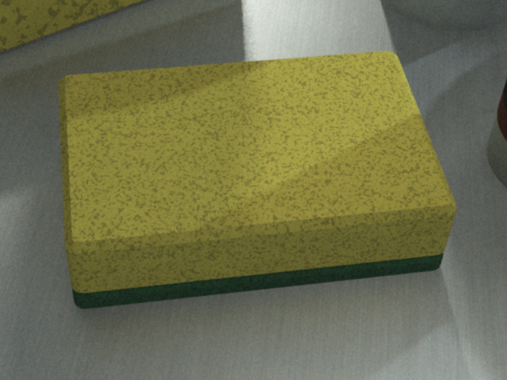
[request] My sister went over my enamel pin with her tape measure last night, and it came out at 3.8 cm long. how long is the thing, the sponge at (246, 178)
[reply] I'd say 9.9 cm.
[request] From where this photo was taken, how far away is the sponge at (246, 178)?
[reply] I'd say 25.5 cm.
